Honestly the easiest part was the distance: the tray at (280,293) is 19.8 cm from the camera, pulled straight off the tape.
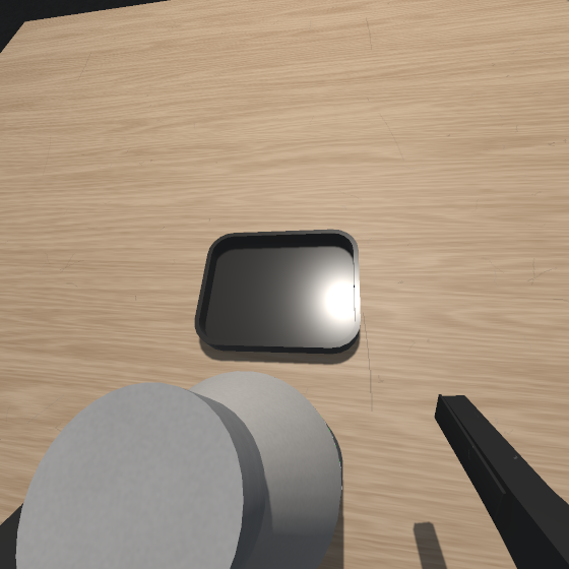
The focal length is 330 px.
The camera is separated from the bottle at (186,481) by 3.9 cm.
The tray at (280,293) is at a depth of 19.8 cm.
